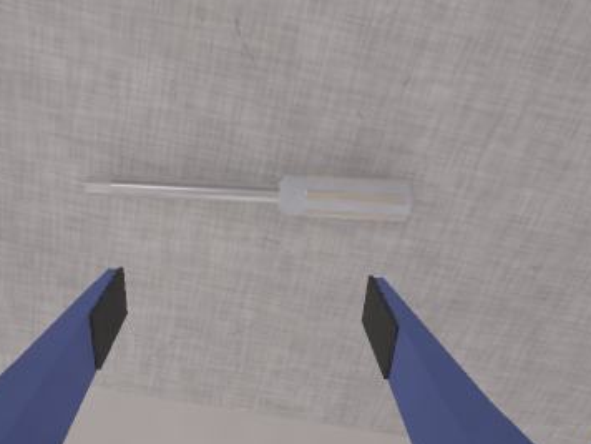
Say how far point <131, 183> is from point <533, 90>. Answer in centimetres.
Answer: About 15.7 cm, straight-line.
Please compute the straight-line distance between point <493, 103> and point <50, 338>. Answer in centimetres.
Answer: roughly 16.8 cm
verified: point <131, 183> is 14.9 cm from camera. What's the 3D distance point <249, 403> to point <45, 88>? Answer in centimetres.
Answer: 17 cm
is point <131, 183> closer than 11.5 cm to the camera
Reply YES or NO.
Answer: NO
